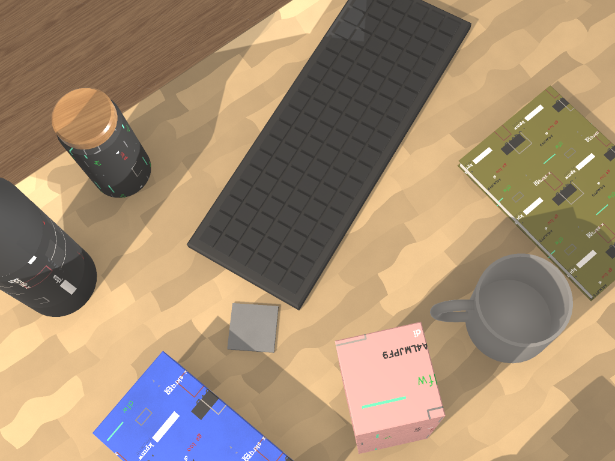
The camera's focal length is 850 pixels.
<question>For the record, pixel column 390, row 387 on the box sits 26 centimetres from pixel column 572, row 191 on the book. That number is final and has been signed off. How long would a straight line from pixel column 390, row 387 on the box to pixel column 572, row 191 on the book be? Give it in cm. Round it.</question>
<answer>26 centimetres</answer>
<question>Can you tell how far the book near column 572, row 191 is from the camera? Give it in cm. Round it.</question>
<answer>~64 centimetres</answer>
